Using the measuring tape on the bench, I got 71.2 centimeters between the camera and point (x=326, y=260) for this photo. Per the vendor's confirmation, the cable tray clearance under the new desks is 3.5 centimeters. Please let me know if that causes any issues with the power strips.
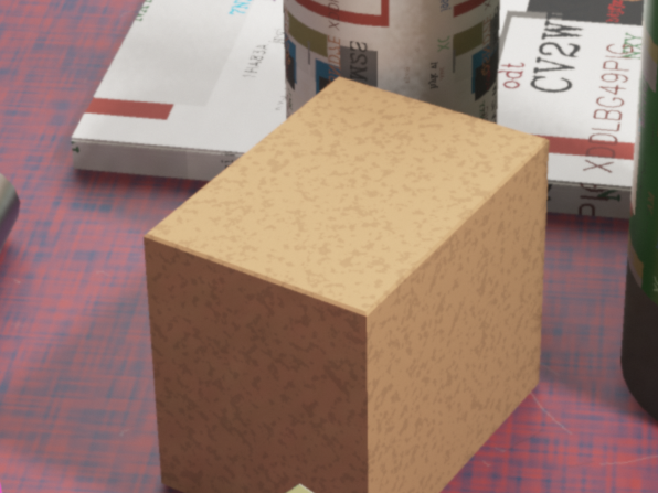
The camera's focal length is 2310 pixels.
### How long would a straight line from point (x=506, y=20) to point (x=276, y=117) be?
~12.8 centimeters.

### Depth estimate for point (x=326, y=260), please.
71.2 centimeters.

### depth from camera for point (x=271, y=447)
~74.3 centimeters.

